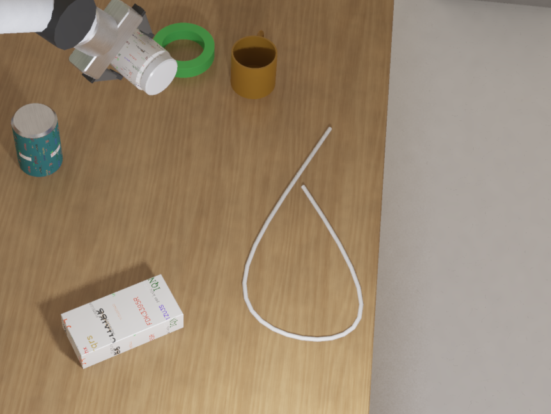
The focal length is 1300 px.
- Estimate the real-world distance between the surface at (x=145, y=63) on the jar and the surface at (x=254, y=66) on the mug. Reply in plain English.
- It comes to 0.42 m.
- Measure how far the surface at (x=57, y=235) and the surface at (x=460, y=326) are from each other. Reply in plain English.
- roughly 1.21 m
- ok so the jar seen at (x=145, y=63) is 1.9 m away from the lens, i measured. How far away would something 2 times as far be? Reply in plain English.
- That would be 3.8 m.
